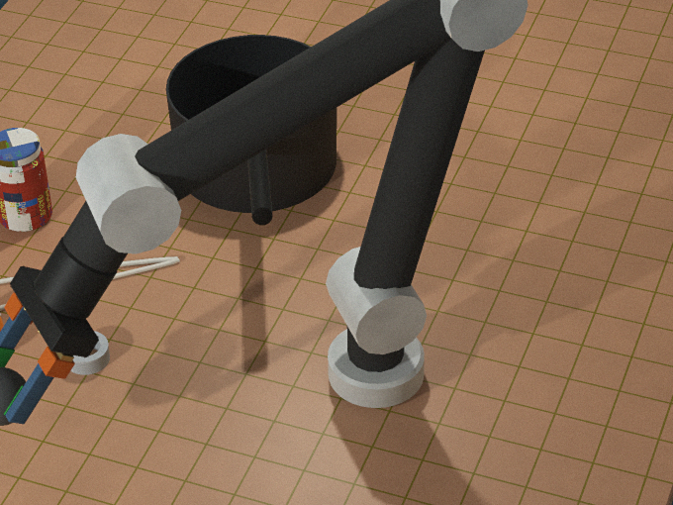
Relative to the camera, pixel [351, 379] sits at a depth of 1.93 m.
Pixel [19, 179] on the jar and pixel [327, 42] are 0.55 m apart.
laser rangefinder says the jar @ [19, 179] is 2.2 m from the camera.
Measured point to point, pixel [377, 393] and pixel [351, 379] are 0.03 m apart.
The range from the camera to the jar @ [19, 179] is 2.2 m.
